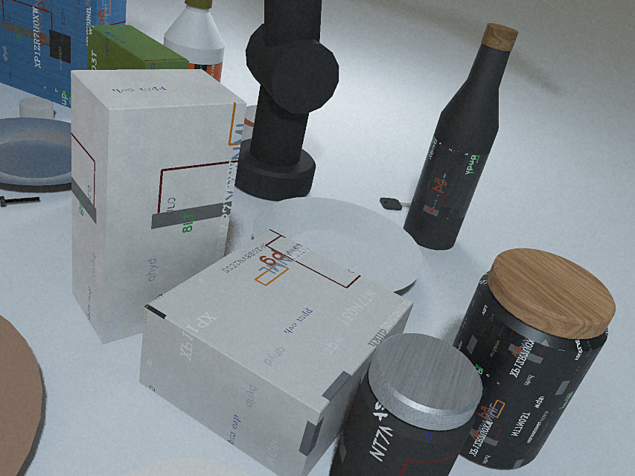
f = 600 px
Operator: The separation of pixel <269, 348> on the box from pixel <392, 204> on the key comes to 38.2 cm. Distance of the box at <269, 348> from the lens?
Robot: 36.8 cm
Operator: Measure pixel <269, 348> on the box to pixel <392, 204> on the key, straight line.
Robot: 38.2 cm
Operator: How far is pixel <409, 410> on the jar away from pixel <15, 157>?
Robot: 50.9 cm
